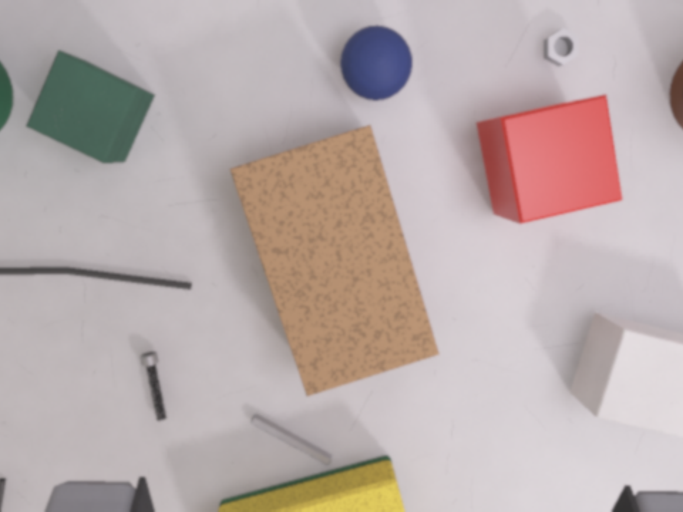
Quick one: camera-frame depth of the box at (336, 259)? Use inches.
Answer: Approximately 13 inches
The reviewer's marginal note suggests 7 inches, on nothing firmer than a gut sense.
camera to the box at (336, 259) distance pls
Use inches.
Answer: Approximately 13 inches
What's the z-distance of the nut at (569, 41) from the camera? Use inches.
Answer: Approximately 14 inches
